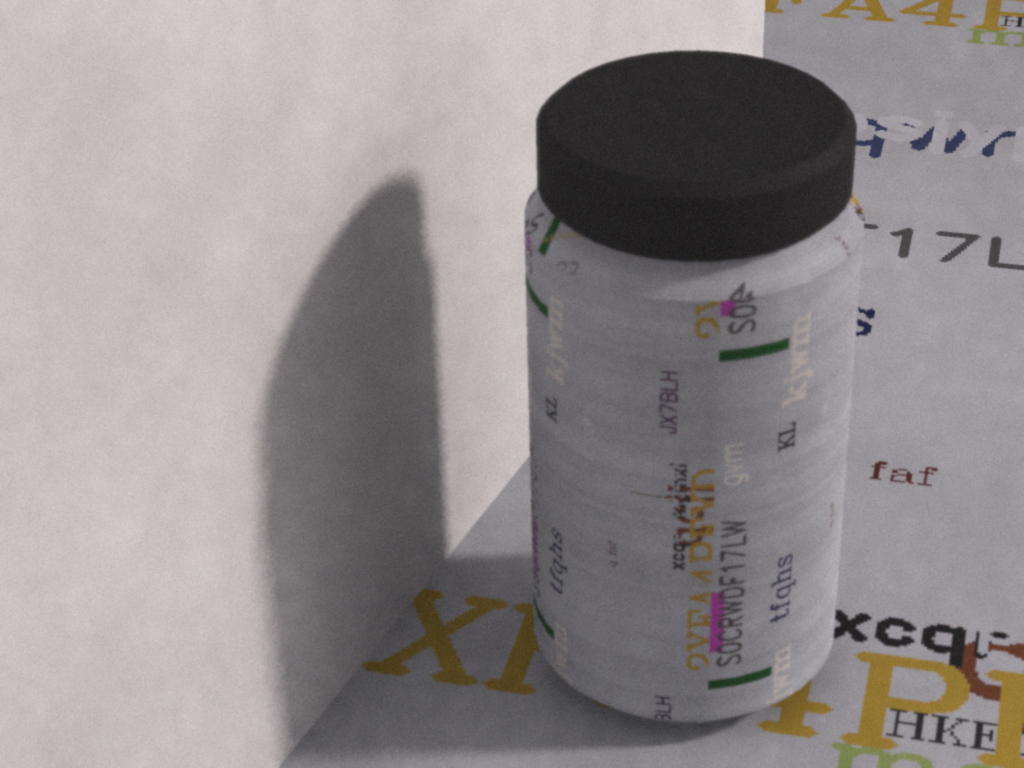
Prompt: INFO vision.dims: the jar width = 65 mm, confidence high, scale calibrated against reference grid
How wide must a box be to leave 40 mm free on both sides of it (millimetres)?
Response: 145 mm

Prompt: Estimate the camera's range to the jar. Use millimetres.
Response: 409 mm

